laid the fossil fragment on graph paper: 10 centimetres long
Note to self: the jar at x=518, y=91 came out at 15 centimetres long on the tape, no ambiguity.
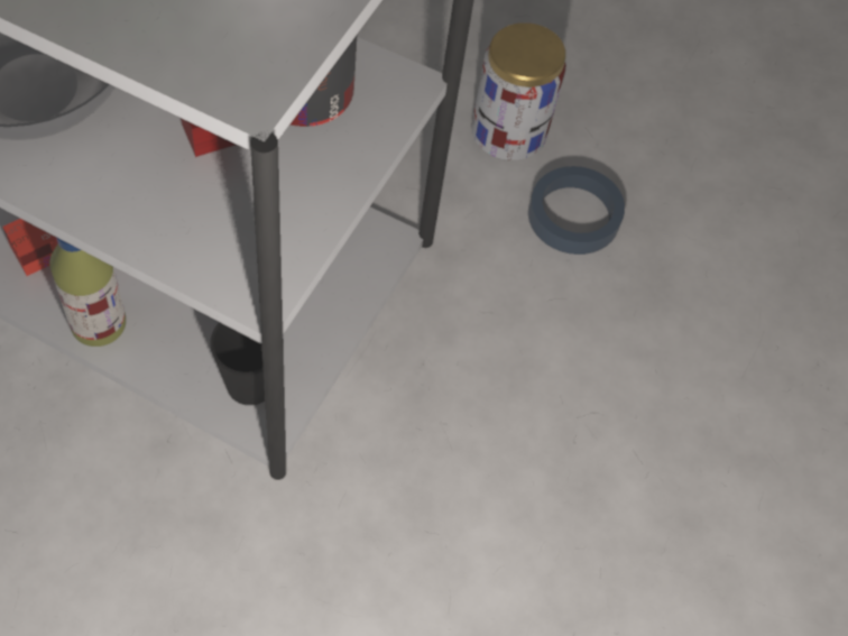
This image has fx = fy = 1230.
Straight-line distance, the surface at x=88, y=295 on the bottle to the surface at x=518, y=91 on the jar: 49.3 centimetres.
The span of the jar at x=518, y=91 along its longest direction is 15 centimetres.
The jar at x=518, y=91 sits 127.9 centimetres from the camera.
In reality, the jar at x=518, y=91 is 8.2 centimetres wide.
